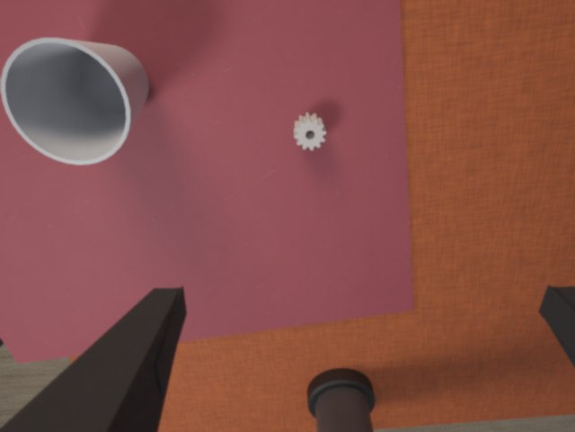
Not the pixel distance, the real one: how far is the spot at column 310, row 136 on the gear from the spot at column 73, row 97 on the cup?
21 centimetres.

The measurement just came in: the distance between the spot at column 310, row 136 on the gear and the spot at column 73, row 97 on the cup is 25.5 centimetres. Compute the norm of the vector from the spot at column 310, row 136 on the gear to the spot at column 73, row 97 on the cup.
25.5 centimetres.

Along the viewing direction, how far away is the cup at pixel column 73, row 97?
43.9 centimetres.

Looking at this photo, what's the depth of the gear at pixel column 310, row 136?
46.9 centimetres.

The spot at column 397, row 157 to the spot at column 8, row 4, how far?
44.3 centimetres.

